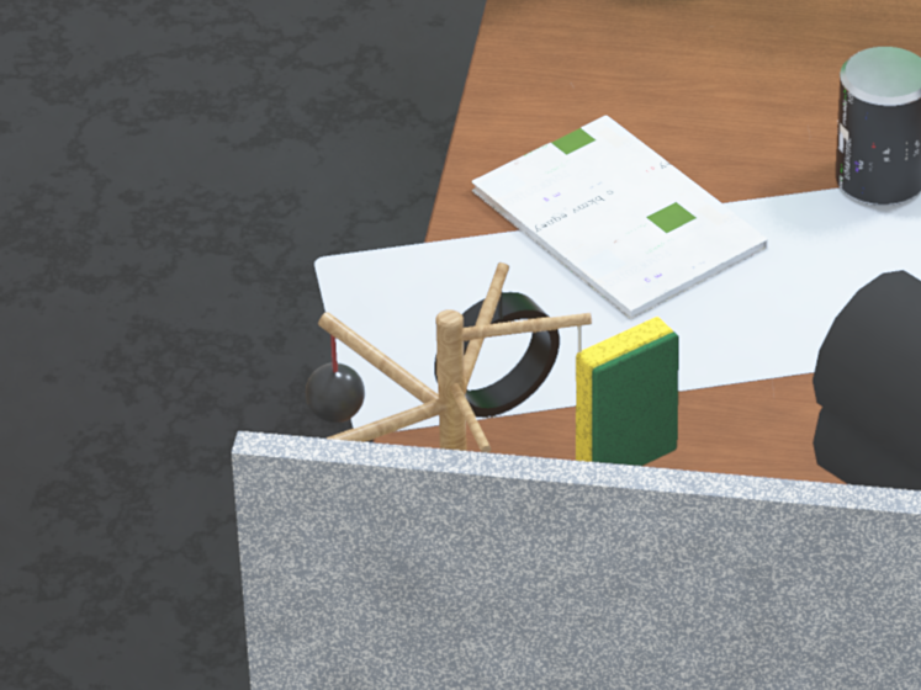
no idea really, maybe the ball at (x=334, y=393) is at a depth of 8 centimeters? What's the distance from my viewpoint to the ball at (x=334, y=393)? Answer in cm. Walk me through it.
Real span ≈ 4.1 cm
Endpoints: (306, 392), (364, 392)
Span in pixels = 364 - 306 = 58 px
Focal length ≈ 3860 px
Distance from the camera = focal length × real span / span in pixels = 3860 × 4.1 / 58 = 272.9 cm
